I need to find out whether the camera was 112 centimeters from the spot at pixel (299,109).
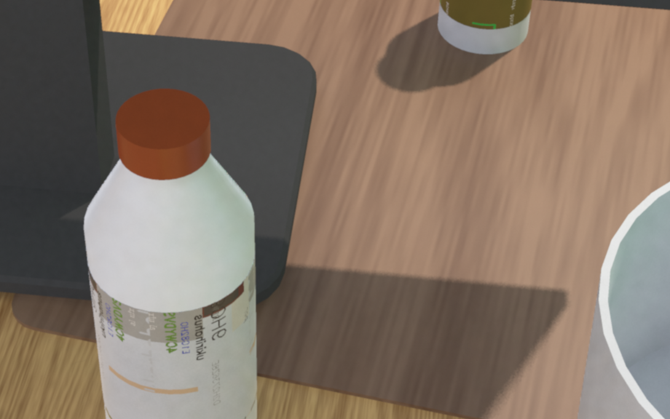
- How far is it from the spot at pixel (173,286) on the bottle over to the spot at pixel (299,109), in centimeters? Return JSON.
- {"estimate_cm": 22.2}
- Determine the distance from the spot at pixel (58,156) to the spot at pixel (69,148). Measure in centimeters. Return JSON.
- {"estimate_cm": 0.7}
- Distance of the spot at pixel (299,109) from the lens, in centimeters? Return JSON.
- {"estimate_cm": 72.5}
